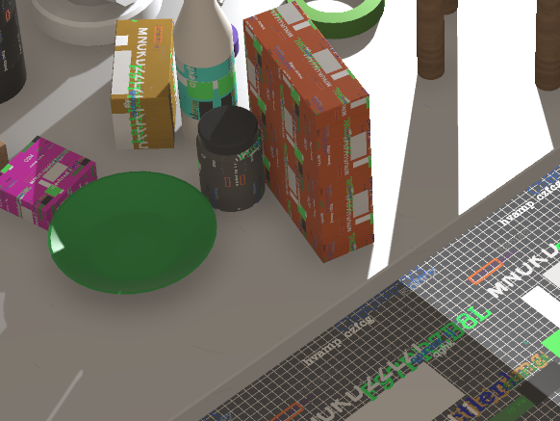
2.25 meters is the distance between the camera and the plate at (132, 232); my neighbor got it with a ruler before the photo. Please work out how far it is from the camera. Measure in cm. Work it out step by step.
Distance ≈ 225.0 cm, as given
No estimate is needed, so the answer is 225.0 cm.
